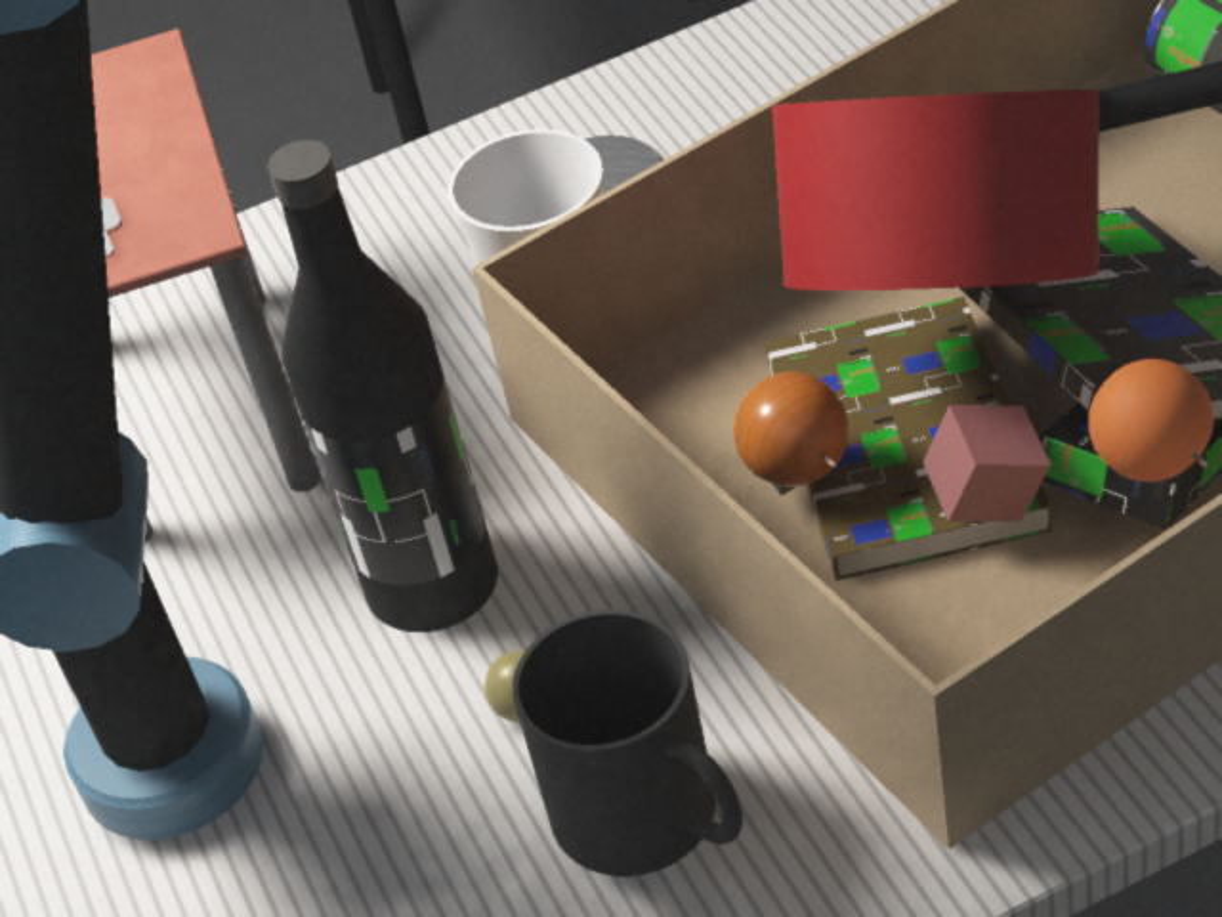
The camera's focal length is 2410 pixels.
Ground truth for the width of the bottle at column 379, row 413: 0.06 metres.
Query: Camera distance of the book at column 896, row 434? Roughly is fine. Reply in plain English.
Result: The range from the camera to the book at column 896, row 434 is 1.08 metres.
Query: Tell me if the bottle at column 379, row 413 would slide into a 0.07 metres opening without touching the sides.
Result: yep
